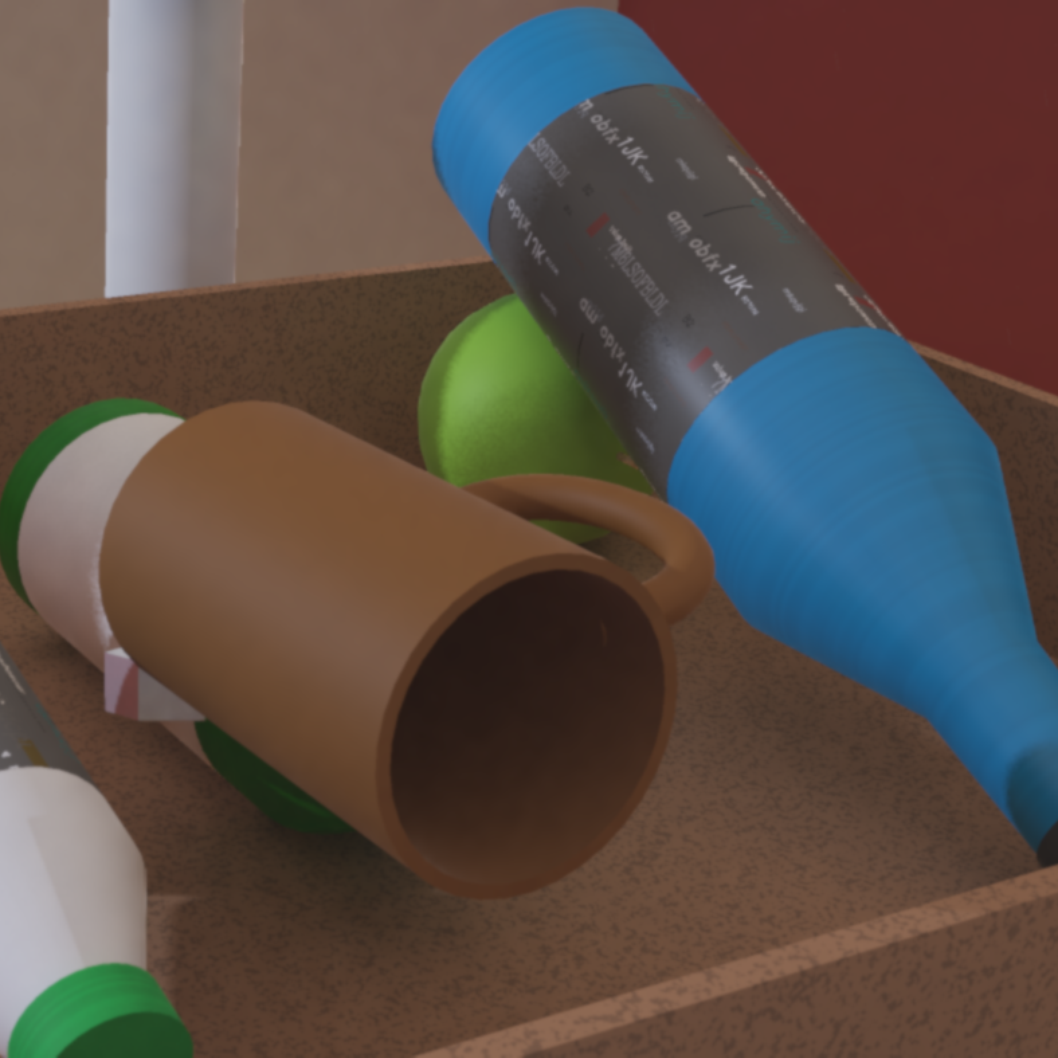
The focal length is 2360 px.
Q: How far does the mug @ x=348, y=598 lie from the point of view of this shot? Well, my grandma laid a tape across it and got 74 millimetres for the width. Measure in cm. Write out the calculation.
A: Actual size ~ 7.4 cm (as stated)
Opposite edges: (336, 814), (431, 474)
Size in pixels = sqrt((431 - 336)**2 + (814 - 474)**2) = 353 px
Distance from the camera = focal length * actual size / size in pixels = 2360 * 7.4 / 353 = 49.5 cm
